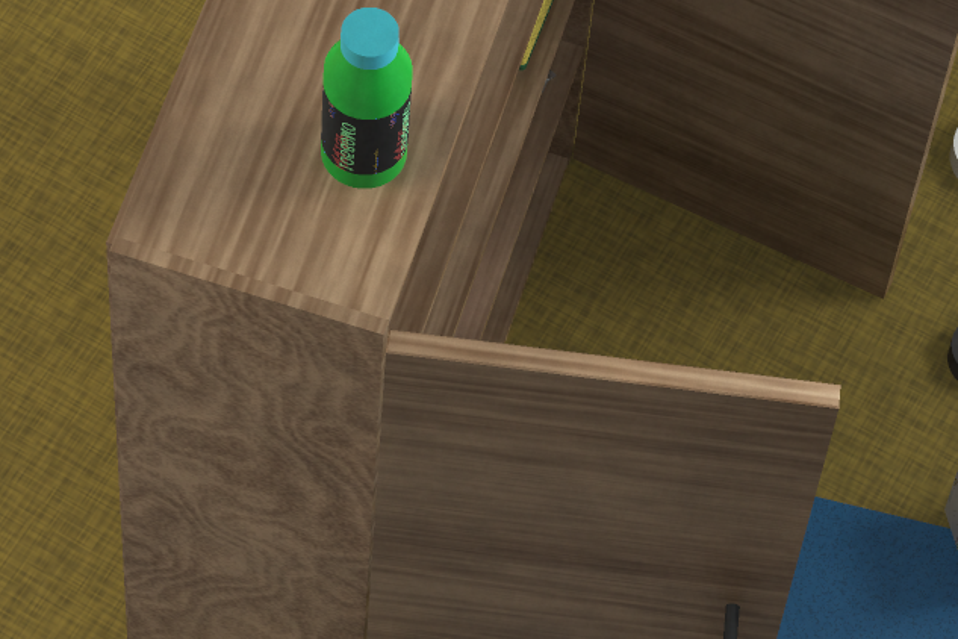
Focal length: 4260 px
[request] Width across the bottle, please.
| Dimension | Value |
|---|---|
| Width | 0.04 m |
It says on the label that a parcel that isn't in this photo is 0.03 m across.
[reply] For the bottle, the width is 0.04 m.
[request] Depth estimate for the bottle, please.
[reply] The bottle sits 1.97 m from the camera.
